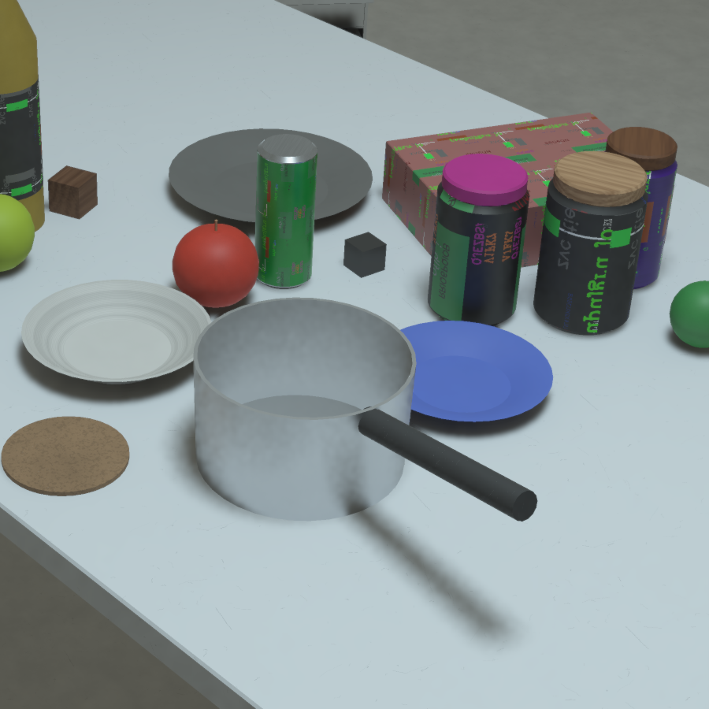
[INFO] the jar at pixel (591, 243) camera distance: 153 centimeters
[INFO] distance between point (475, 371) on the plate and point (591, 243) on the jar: 15 centimeters
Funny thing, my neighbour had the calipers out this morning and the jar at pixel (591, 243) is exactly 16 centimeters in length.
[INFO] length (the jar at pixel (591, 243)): 16 centimeters
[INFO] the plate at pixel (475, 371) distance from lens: 154 centimeters
